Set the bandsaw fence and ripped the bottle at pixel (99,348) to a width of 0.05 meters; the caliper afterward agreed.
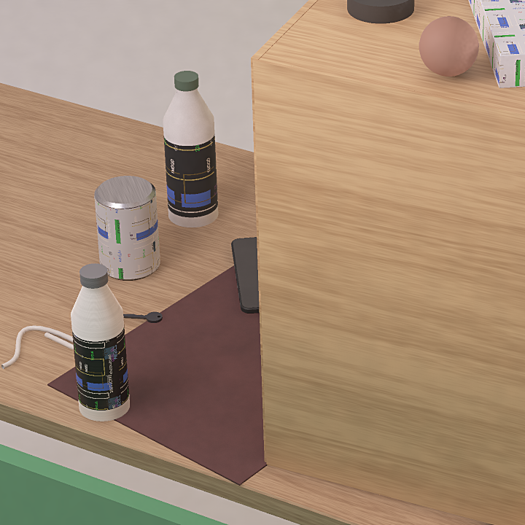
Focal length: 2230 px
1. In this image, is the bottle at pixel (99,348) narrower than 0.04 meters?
no
